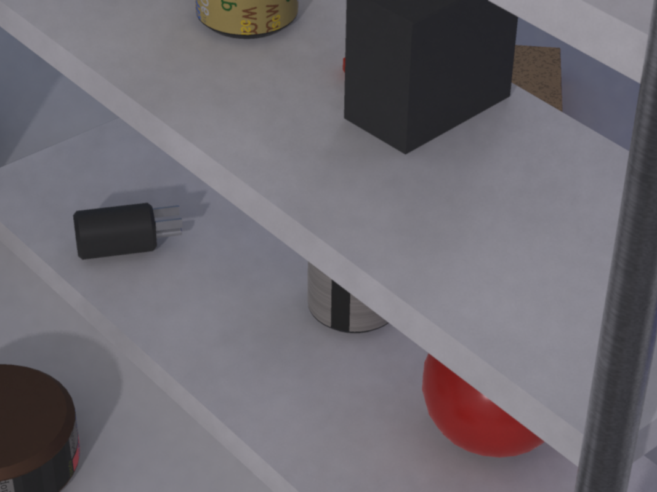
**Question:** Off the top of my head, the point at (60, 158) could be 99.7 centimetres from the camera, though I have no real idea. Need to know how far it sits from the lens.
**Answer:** The point at (60, 158) sits 99.6 centimetres from the camera.

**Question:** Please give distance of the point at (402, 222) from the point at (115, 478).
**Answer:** The segment joining the point at (402, 222) and the point at (115, 478) has a length of 23.5 centimetres.

